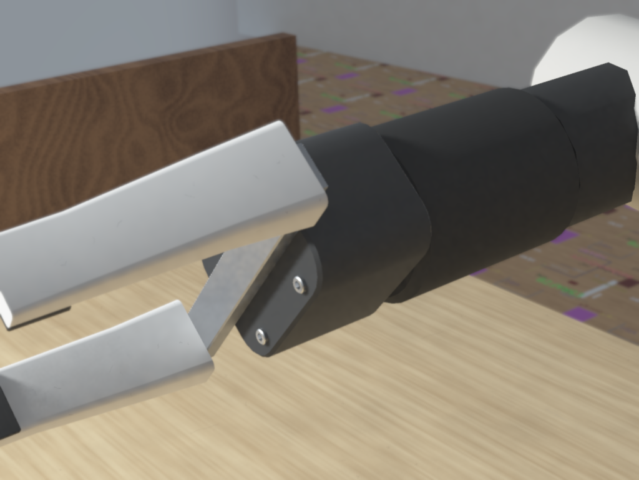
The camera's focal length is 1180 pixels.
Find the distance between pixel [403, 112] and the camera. Around 401.5 cm
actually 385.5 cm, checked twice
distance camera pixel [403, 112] 385.5 cm
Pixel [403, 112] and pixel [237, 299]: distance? Around 355.4 cm
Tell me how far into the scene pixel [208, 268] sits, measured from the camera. Around 36.2 cm
